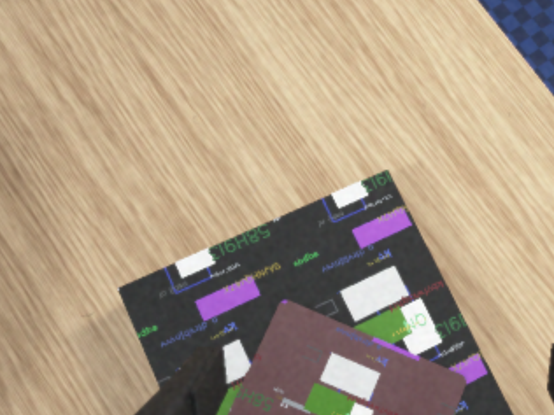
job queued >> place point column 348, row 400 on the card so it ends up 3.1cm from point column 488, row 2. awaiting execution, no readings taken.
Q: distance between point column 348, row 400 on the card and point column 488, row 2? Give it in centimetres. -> Approx. 125.4cm.
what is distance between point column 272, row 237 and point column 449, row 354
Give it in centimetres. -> Approx. 9.1cm.
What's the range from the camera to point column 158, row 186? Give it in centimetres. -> Approx. 27.7cm.
